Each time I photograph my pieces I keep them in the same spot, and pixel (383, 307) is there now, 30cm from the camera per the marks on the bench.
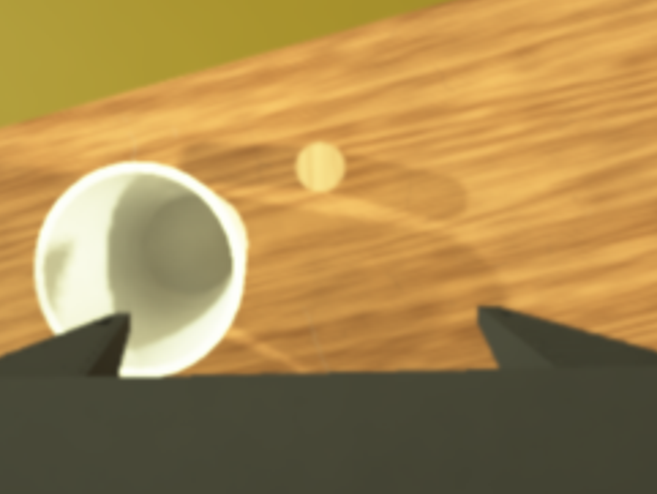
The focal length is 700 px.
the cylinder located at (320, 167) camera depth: 25cm
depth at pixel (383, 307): 30cm
